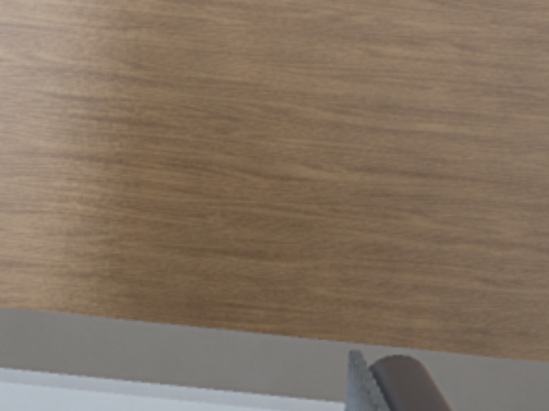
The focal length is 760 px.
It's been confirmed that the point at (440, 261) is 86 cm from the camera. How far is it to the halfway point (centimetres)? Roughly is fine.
It works out to 43 cm.
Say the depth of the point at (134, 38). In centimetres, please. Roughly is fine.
Depth: 74 cm.
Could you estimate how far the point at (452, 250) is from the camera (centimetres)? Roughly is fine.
The camera is 86 cm from the point at (452, 250).
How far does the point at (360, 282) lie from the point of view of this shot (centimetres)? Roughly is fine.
86 cm from the camera.
